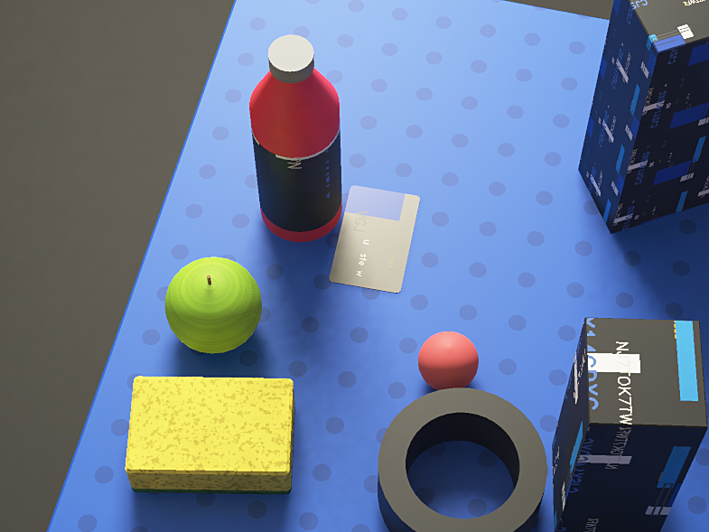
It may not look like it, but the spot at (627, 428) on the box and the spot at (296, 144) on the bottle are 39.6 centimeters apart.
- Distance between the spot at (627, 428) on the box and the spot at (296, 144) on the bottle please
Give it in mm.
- 396 millimeters
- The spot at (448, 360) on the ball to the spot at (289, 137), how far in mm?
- 239 millimeters
